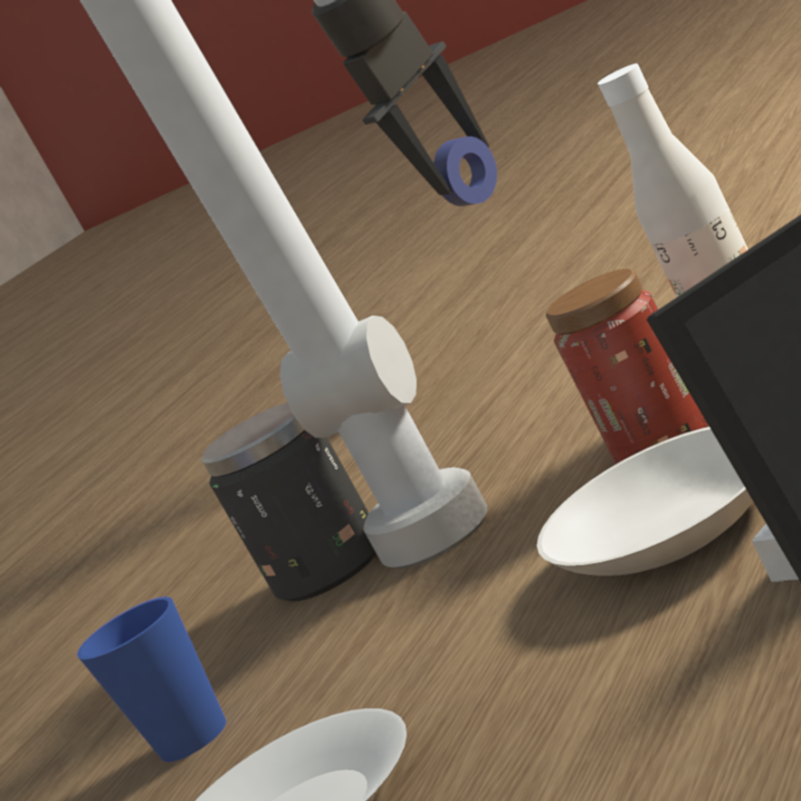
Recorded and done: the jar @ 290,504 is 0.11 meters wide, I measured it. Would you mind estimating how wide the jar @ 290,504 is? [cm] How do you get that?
Actual span = 11.0 cm (given)
So the width is 11.0 cm.
